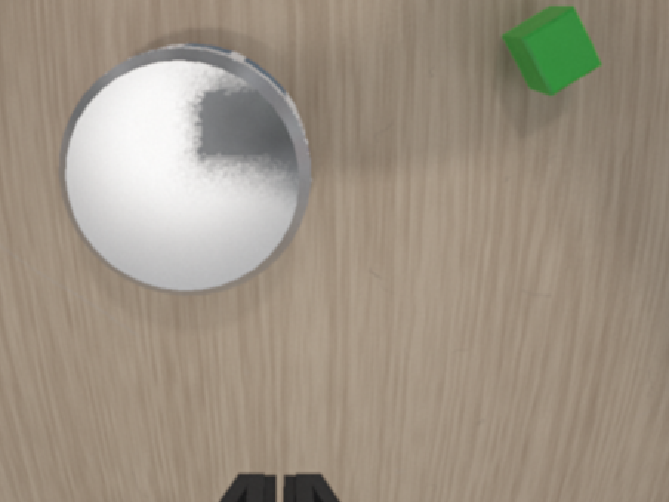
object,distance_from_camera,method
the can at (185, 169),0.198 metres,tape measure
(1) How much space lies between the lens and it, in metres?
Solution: 0.198 m
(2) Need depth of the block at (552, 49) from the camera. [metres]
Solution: approx. 0.204 m
